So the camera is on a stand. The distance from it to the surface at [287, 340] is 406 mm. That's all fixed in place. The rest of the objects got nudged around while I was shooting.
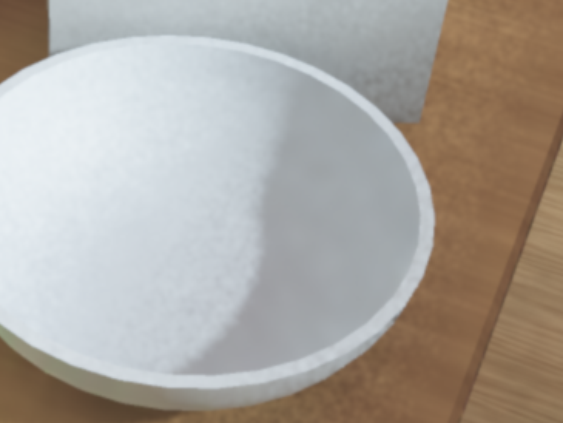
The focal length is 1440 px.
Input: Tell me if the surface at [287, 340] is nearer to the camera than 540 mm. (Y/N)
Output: Y
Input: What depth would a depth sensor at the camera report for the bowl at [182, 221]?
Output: approx. 436 mm
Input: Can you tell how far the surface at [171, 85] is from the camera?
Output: approx. 446 mm
